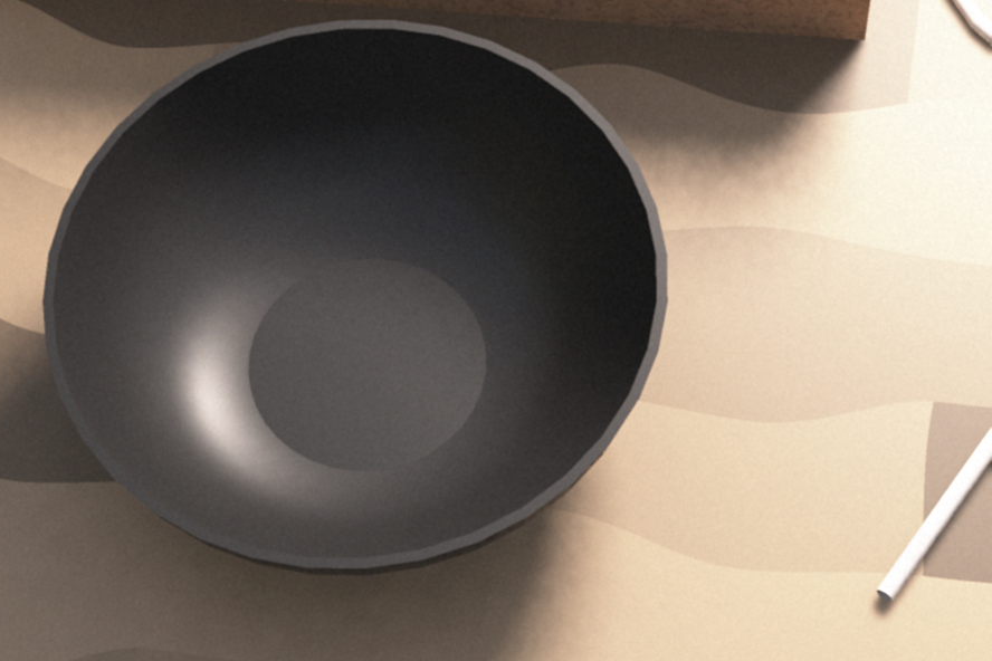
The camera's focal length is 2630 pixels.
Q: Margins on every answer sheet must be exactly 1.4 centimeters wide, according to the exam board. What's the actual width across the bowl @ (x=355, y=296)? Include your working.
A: Distance from the camera ≈ 73.6 cm
Opposite edges: (43, 297), (667, 297)
Apparent size = 667 - 43 = 624 px
Actual size = distance from the camera · apparent size / focal length = 73.6 · 624 / 2630 = 17.5 cm
